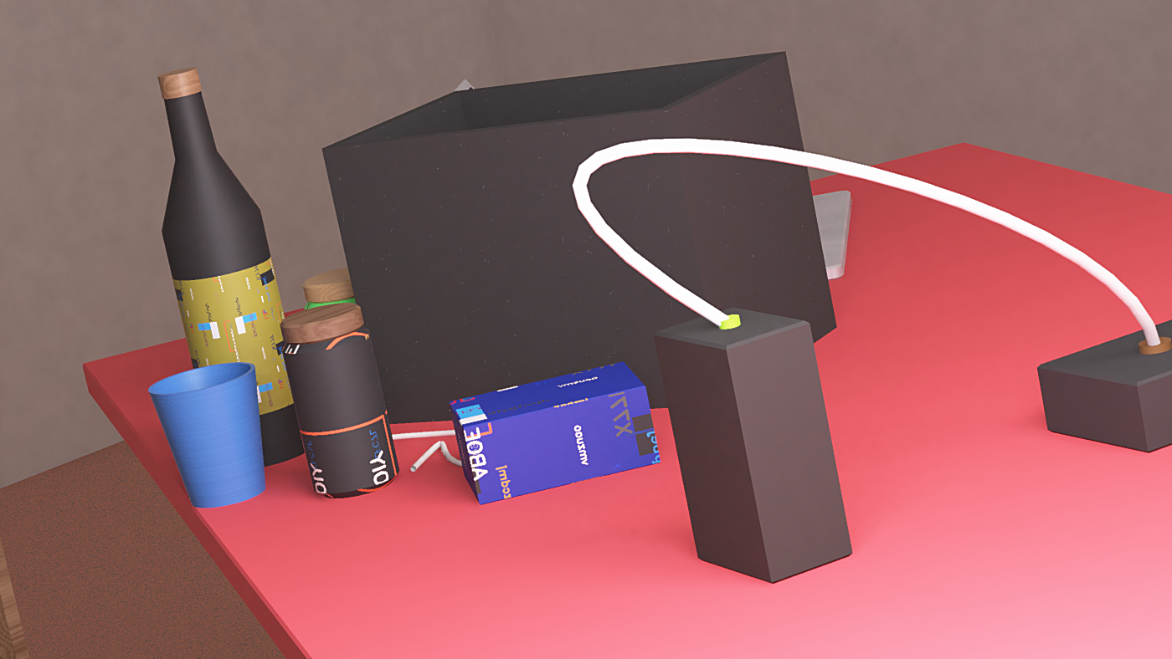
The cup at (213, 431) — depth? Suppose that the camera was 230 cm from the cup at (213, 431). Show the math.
Depth = 230.0 cm (as stated)
There's nothing to calculate: the depth is 230.0 cm.
